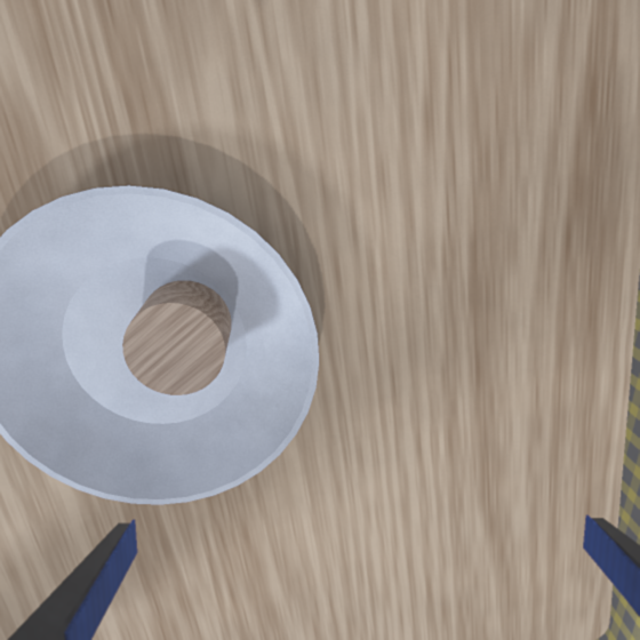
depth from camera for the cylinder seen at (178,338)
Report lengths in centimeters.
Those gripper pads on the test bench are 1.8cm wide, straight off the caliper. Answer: 22.2
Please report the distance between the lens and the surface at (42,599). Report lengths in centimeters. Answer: 31
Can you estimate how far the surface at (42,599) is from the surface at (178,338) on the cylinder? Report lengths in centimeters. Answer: 20.4
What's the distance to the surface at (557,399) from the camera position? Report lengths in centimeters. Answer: 28.8
